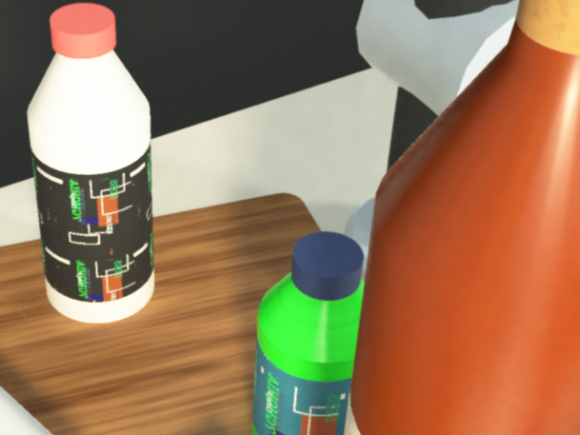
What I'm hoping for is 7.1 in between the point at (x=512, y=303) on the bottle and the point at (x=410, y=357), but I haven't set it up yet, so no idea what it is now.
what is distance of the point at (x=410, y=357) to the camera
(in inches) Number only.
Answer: 12.7
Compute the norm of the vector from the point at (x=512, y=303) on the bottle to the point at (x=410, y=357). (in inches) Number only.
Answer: 1.6
